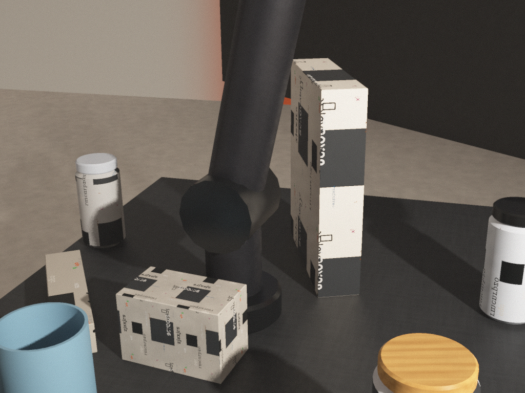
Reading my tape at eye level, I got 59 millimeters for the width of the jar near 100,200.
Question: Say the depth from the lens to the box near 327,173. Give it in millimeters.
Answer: 786

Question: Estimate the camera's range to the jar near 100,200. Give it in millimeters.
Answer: 954

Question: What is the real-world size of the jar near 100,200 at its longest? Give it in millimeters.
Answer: 134

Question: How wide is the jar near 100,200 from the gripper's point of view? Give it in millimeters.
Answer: 59

